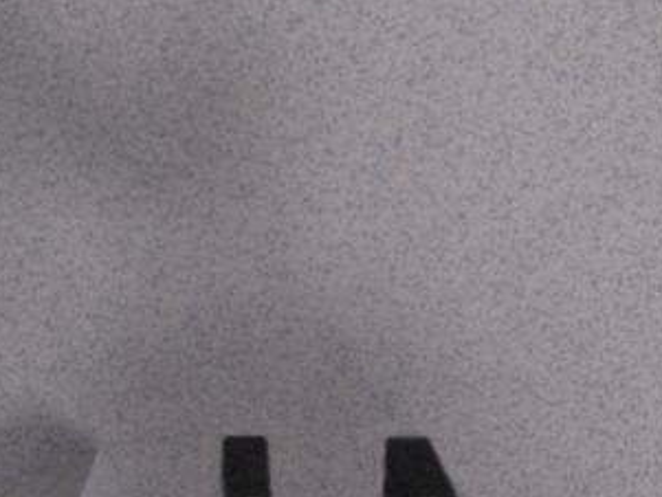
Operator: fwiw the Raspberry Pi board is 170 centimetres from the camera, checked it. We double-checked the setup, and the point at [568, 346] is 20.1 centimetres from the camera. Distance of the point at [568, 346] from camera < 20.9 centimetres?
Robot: Yes.
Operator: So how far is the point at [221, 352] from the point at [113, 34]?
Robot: Approx. 9.7 centimetres.
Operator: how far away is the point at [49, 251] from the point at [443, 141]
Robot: Approx. 11.6 centimetres.
